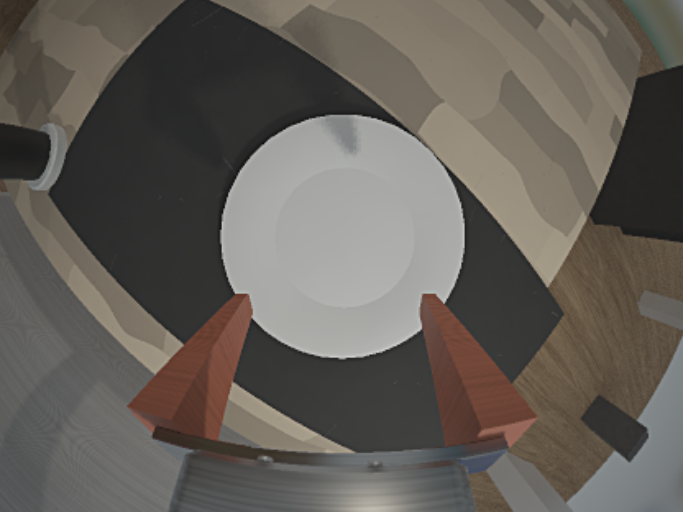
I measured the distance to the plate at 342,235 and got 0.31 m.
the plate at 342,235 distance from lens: 0.31 m
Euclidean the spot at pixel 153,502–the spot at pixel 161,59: 0.755 m
